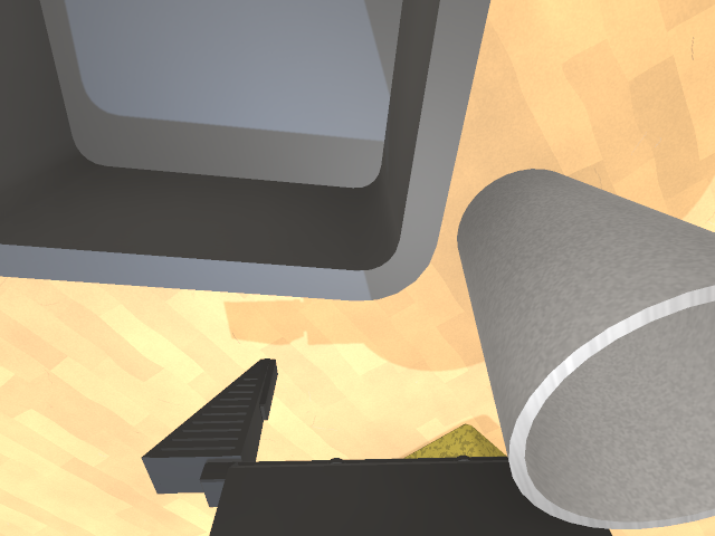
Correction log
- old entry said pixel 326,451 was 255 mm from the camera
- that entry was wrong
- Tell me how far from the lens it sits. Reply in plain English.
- It's roughly 209 mm from the lens.
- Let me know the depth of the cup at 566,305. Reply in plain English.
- About 73 mm.
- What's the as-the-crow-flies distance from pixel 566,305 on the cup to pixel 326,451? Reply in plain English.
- My estimate is 169 mm.
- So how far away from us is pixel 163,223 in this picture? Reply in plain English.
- Looks like 100 mm.
